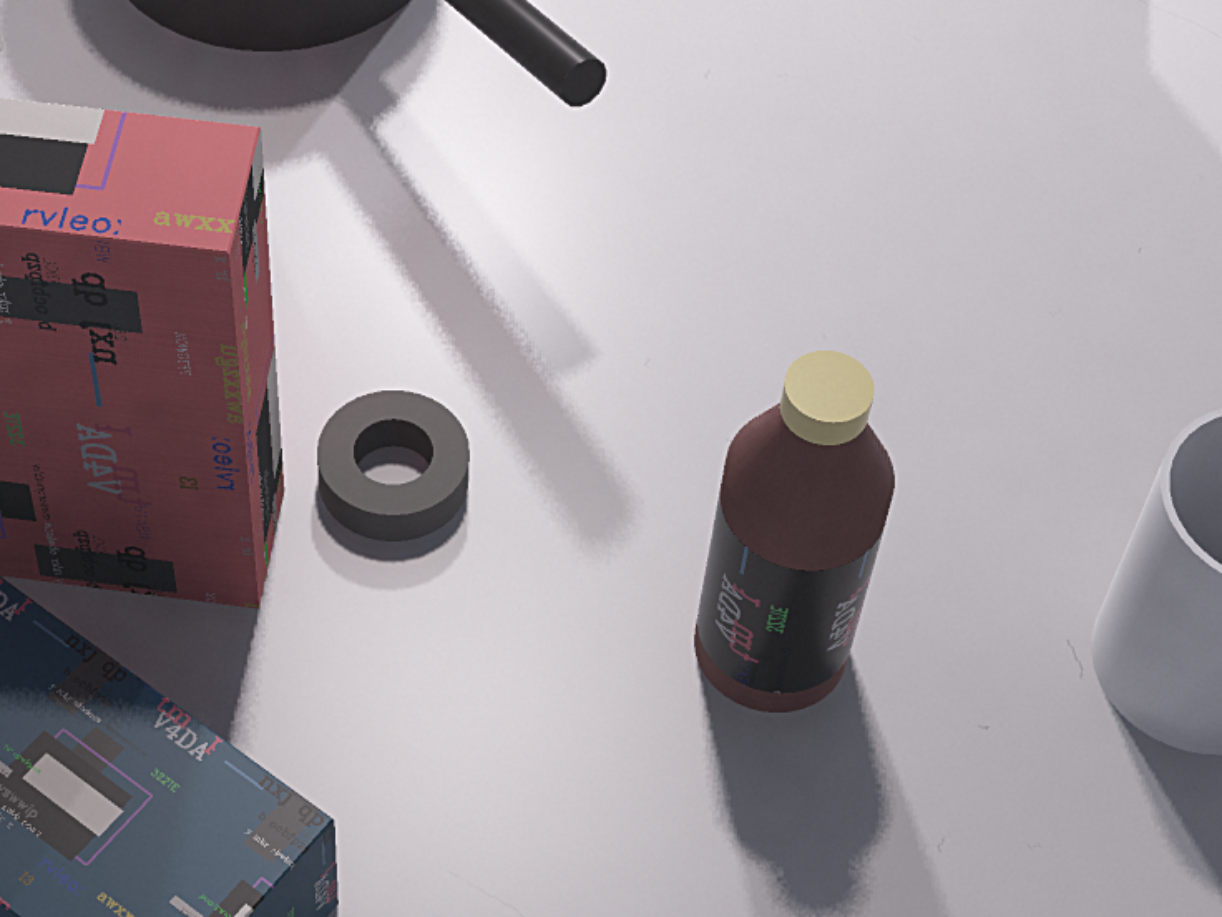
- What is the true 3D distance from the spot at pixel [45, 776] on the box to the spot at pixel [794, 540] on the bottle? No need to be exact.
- approx. 27 centimetres
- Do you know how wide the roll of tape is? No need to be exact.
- approx. 6 centimetres
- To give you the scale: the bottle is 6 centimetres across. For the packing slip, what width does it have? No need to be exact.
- 6 centimetres
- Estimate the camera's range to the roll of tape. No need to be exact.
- approx. 105 centimetres
